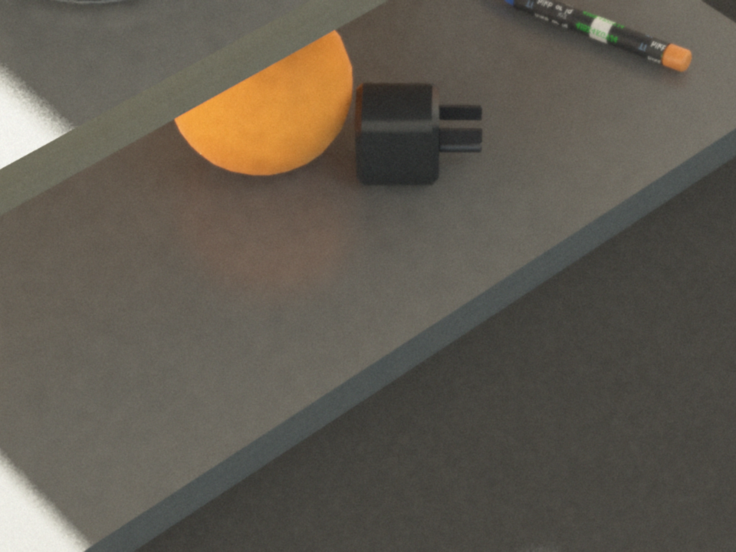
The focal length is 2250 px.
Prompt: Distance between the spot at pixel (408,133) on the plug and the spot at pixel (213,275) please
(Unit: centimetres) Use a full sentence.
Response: The 3D distance between the spot at pixel (408,133) on the plug and the spot at pixel (213,275) comes to 8.7cm.

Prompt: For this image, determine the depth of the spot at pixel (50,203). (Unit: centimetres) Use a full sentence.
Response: The depth of the spot at pixel (50,203) is 83.5cm.

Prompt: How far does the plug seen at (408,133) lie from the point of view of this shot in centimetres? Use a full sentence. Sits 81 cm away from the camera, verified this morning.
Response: Along the camera's viewing axis, the plug seen at (408,133) is 81cm out.

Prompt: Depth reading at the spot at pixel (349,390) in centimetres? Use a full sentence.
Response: The camera is separated from the spot at pixel (349,390) by 77.2cm.

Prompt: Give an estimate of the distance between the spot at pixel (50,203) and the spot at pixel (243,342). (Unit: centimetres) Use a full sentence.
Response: The vector from the spot at pixel (50,203) to the spot at pixel (243,342) has a length of 10.2cm.

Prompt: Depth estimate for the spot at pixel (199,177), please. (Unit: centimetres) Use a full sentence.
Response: Relative to the camera, the spot at pixel (199,177) sits at a depth of 84cm.

